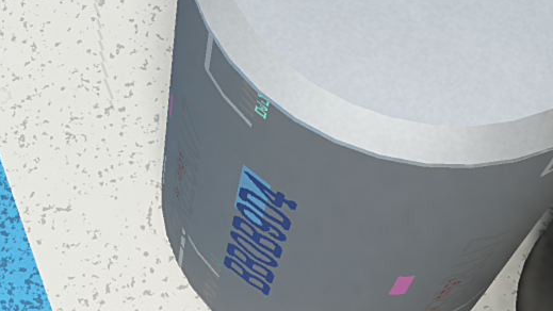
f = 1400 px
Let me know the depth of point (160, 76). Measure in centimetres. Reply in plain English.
Approximately 31.8 centimeters.
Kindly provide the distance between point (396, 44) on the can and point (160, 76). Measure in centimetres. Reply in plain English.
Just about 12.5 centimeters.
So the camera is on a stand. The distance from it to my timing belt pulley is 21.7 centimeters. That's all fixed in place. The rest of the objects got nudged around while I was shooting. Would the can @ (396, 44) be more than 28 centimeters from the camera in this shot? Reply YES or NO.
NO
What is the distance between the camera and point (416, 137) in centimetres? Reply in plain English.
Estimated at 19.6 centimeters.
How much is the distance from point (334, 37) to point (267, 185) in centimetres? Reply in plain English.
Just about 3.3 centimeters.
